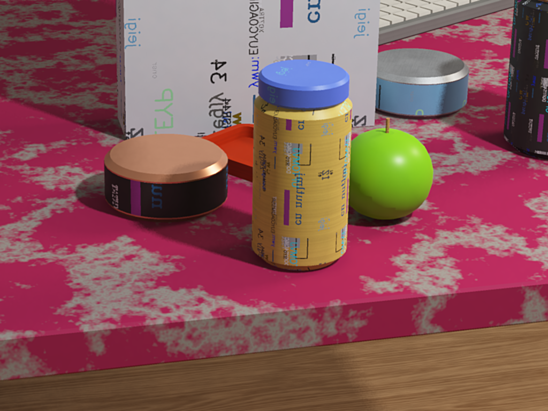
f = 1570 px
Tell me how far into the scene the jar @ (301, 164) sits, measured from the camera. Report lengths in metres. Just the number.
0.96
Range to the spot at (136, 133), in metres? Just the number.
1.2
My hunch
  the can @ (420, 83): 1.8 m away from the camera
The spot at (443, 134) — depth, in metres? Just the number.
1.23
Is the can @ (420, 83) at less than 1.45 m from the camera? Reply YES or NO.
YES
